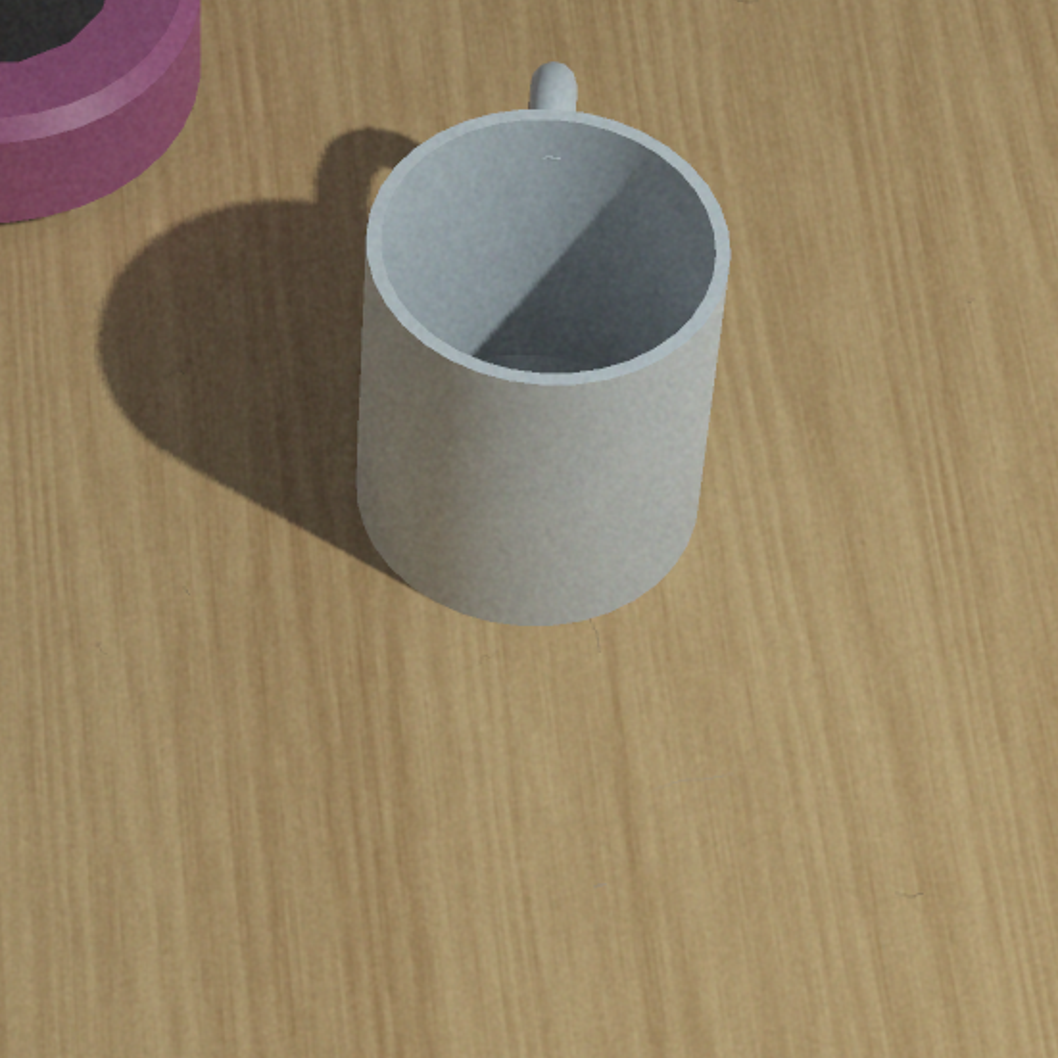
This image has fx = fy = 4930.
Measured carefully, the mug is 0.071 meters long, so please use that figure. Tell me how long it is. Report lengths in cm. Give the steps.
Real span ≈ 7.1 cm (as stated)
Answer: 7.1 cm
